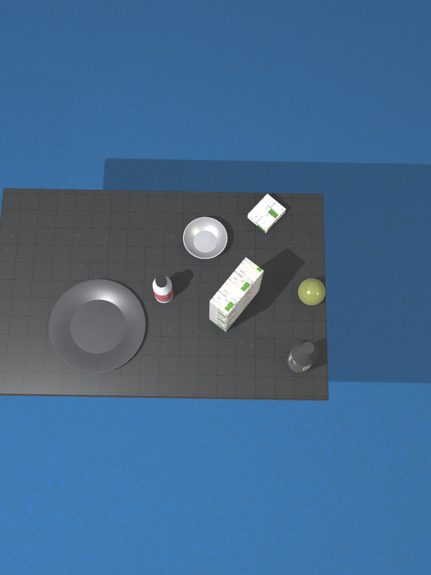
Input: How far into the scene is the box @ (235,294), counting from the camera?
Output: 1.85 m
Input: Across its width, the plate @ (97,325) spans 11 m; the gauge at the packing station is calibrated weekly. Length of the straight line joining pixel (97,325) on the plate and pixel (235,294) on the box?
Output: 0.41 m
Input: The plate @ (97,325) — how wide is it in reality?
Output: About 0.26 m, going by the photo. Is 11 m a typo?
